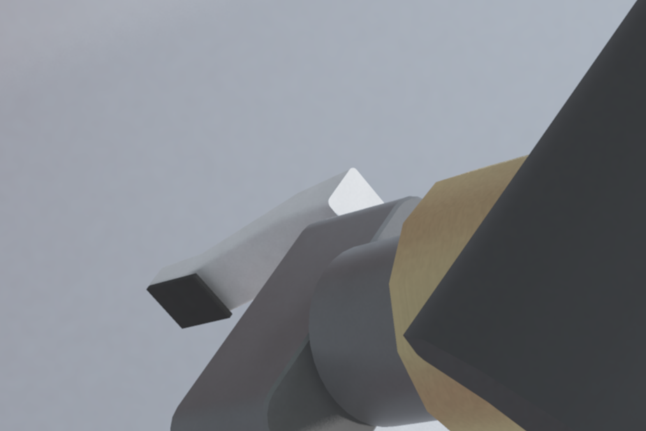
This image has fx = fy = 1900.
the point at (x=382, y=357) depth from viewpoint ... 0.5m
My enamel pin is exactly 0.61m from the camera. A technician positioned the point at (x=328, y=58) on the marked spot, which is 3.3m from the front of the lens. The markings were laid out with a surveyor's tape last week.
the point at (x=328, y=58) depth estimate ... 3.3m
